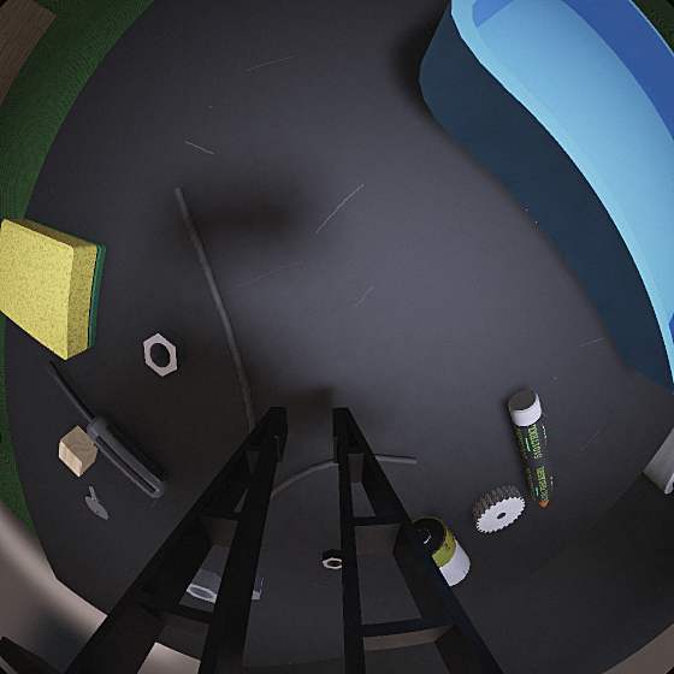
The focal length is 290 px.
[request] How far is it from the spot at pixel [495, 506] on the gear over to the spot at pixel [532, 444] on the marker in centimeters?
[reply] roughly 5.4 cm
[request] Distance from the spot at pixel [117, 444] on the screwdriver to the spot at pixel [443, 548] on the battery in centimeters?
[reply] roughly 20.7 cm
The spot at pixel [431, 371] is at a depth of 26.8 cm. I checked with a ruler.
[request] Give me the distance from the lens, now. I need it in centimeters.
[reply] 26.8 cm
